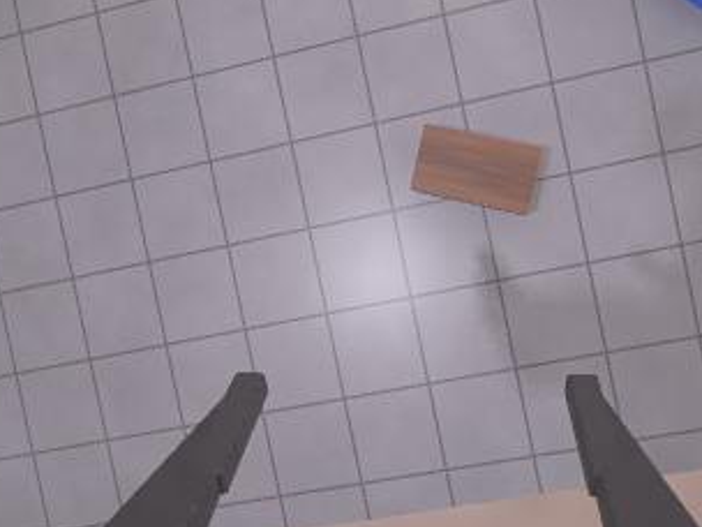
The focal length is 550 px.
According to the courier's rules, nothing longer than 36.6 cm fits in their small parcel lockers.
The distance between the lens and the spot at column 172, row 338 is 39.4 cm.
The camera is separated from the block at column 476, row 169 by 30.3 cm.
